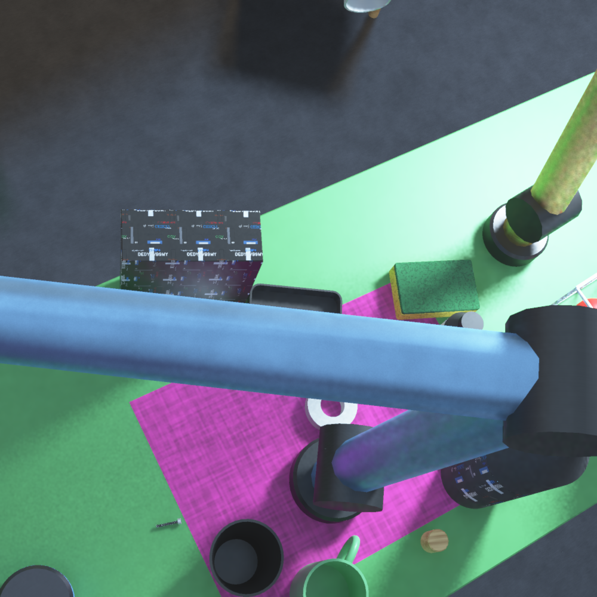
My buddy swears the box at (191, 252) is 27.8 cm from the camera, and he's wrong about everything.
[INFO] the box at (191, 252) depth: 97.7 cm
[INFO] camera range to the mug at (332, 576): 111 cm
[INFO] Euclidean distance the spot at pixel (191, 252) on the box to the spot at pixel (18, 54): 150.5 cm
